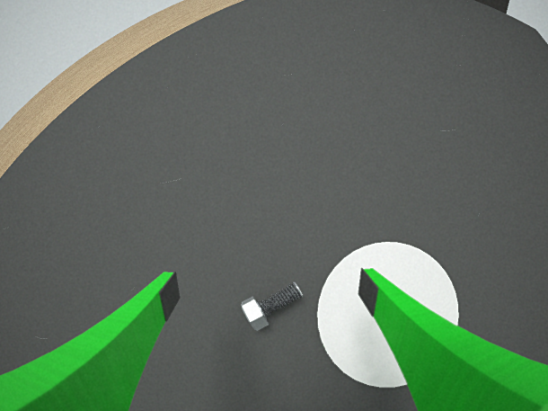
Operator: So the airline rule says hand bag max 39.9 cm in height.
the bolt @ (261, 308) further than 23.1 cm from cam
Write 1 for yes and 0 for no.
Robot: 0
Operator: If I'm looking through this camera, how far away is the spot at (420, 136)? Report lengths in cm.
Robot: It's 23.6 cm away.
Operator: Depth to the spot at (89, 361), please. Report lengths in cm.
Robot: It's roughly 4.2 cm from the lens.
